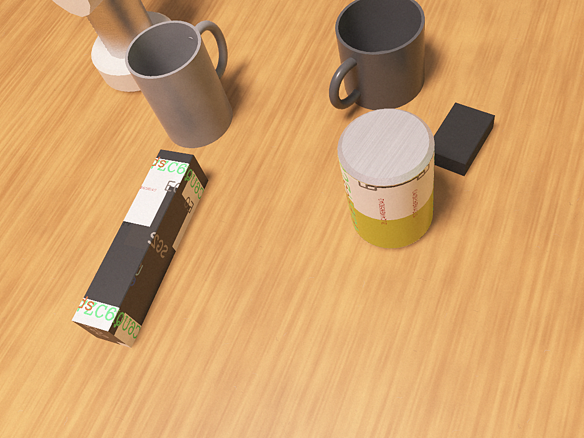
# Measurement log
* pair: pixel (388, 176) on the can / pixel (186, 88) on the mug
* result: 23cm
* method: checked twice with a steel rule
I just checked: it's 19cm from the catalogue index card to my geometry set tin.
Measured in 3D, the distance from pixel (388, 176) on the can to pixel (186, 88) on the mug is 23cm.
